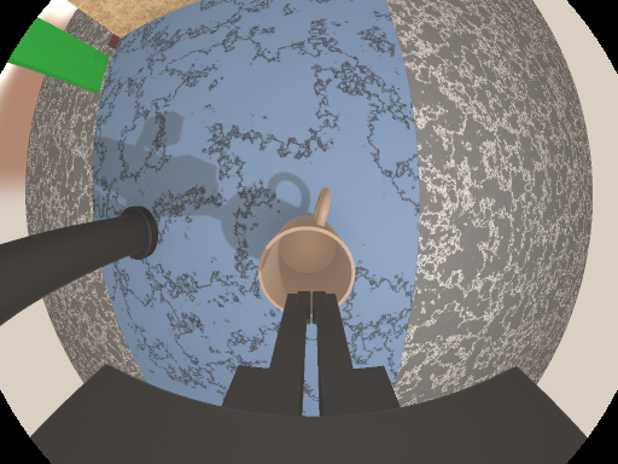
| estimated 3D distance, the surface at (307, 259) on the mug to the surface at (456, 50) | 2031 mm |
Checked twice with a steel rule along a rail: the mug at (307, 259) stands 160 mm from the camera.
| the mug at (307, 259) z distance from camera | 160 mm |
